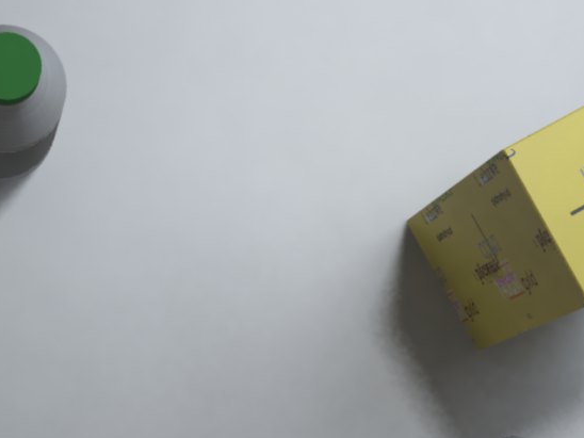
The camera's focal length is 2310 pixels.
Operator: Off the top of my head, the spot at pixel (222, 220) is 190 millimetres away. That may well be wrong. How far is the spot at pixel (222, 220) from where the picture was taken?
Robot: 1145 millimetres.
